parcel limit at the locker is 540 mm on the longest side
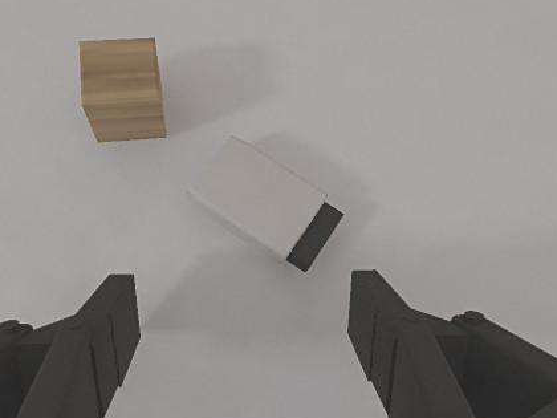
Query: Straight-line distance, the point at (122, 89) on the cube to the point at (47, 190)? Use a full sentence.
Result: The straight-line distance between the point at (122, 89) on the cube and the point at (47, 190) is 47 mm.
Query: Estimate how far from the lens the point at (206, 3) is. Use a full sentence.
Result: The depth at the point at (206, 3) is 207 mm.
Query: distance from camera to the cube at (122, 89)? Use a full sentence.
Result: The cube at (122, 89) is at a depth of 154 mm.
